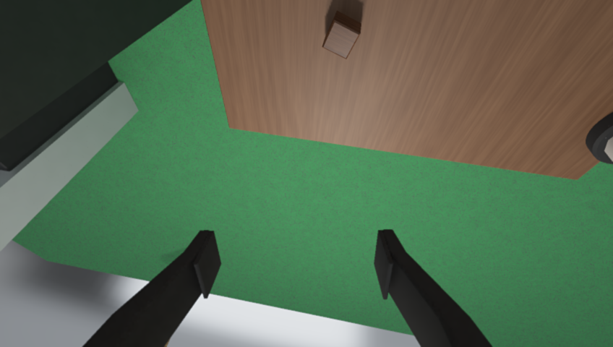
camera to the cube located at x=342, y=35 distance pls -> ~0.278 m
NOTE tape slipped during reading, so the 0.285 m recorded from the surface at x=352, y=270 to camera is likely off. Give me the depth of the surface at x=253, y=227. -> ~2.379 m
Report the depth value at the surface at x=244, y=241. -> ~2.635 m
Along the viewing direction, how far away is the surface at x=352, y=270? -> ~2.687 m
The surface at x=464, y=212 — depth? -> ~1.728 m
